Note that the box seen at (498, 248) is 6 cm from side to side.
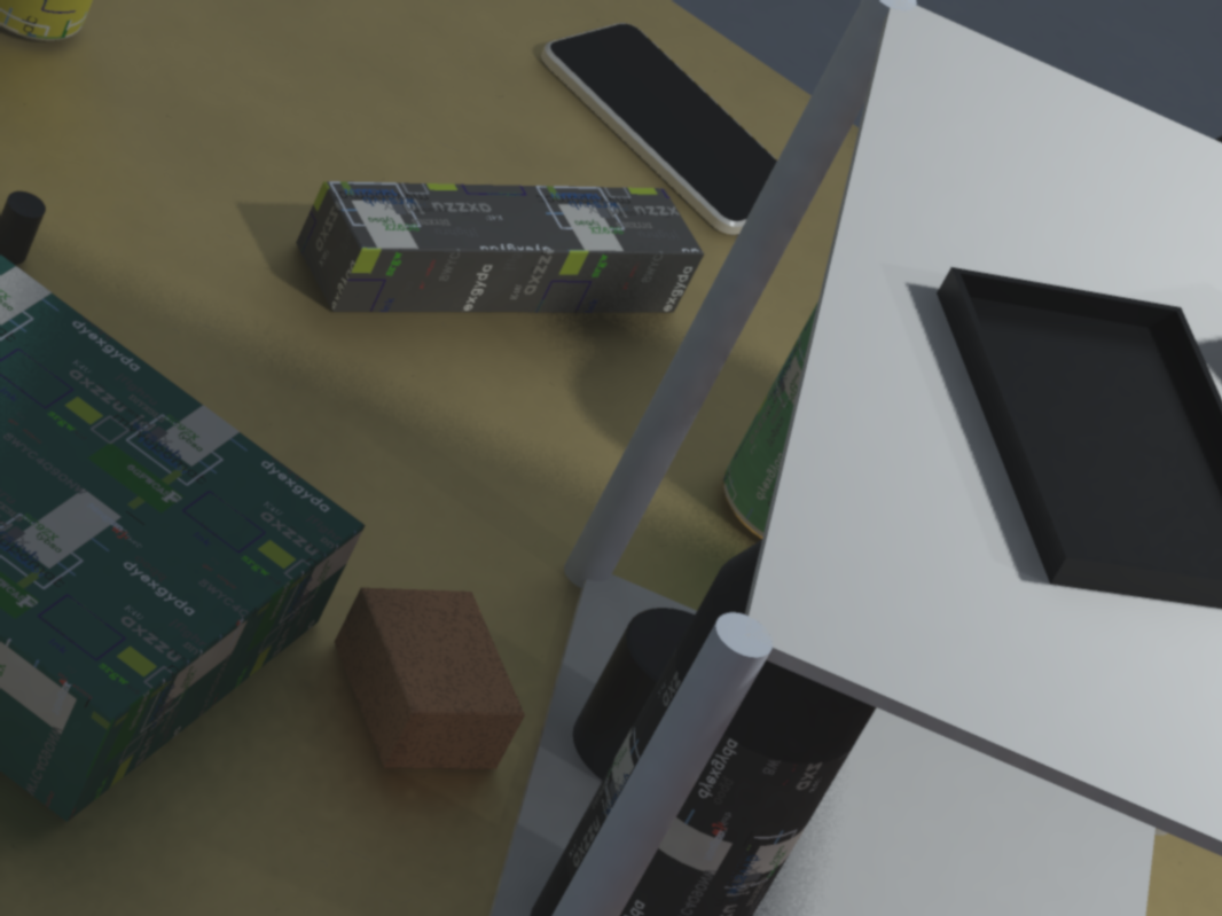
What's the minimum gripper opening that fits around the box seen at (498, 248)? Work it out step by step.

Real size = 6.0 cm (your figure)
So the width is 6.0 cm.
